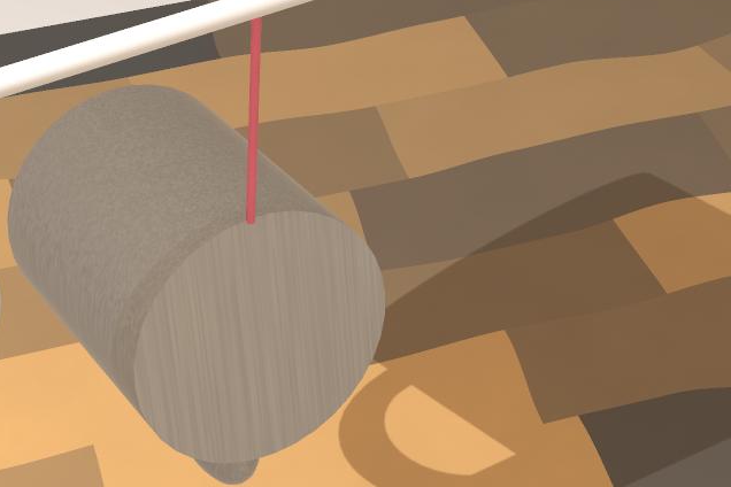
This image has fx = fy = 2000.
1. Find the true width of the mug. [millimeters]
75 mm
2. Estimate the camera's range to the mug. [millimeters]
530 mm
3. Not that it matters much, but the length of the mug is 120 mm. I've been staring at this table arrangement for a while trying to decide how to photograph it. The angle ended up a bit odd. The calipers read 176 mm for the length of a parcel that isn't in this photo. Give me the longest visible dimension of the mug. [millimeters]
120 mm
